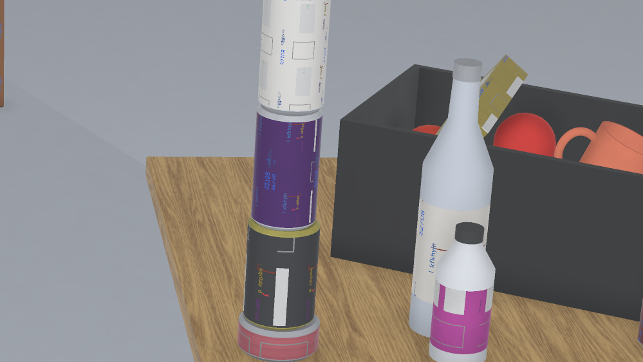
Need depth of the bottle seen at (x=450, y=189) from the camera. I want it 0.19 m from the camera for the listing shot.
Around 2.07 m

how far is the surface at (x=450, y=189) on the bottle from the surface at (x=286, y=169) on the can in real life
Around 0.2 m

